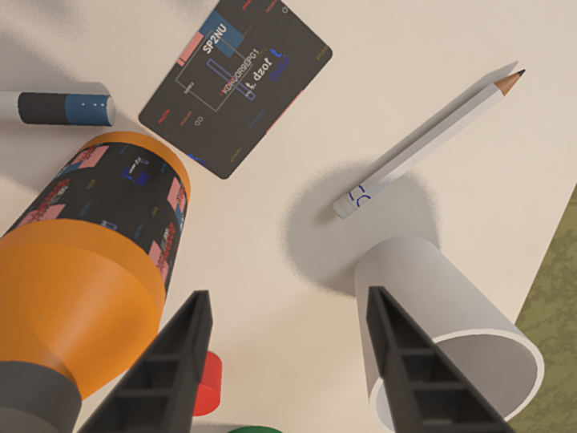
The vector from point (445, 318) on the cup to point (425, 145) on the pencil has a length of 0.087m.
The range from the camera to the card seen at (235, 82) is 0.202m.
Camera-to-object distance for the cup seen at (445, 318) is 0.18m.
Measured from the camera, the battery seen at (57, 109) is 0.185m away.
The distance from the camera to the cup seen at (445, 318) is 0.18m.
